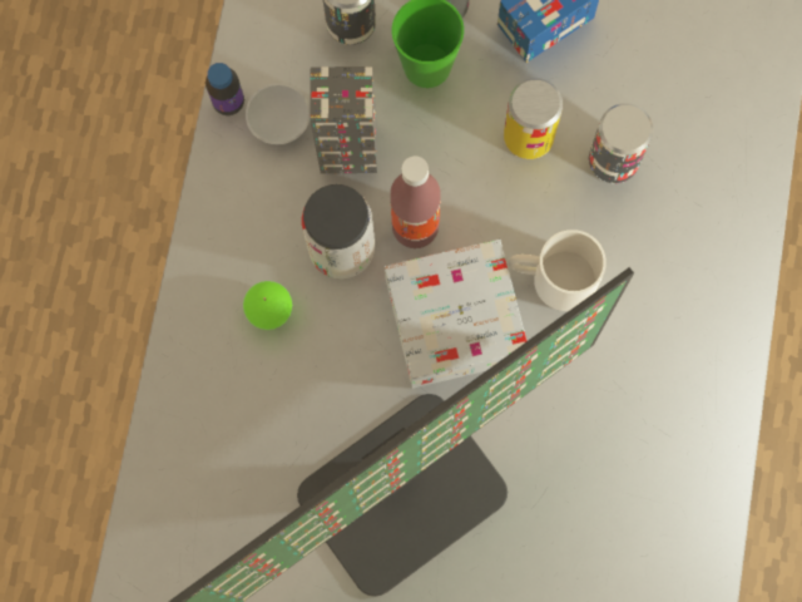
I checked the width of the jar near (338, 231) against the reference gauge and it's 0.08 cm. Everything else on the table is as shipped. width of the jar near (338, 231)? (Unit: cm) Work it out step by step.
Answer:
0.08 cm can't be right, so I'll go by the picture.
Distance ≈ 177.3 cm
Opposite edges: (304, 235), (372, 227)
Size in pixels = sqrt((372 - 304)^2 + (235 - 227)^2) = 68 px
Focal length ≈ 1500 px
Real size = distance * size in pixels / focal length = 177.3 * 68 / 1500 = 8.0 cm
